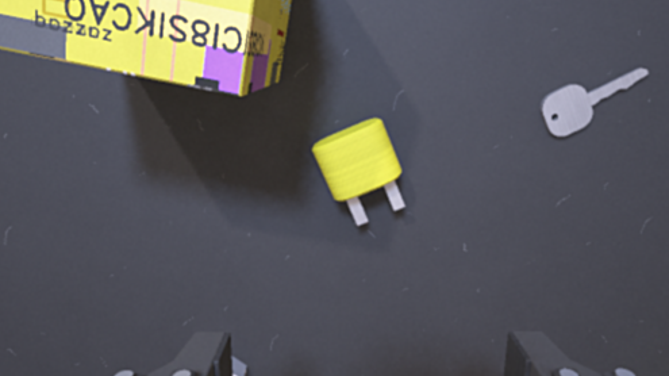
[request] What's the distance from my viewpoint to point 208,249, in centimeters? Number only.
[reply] 26.5
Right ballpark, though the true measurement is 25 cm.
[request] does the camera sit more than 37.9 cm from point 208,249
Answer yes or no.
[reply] No.
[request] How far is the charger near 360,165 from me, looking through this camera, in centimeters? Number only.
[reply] 21.2
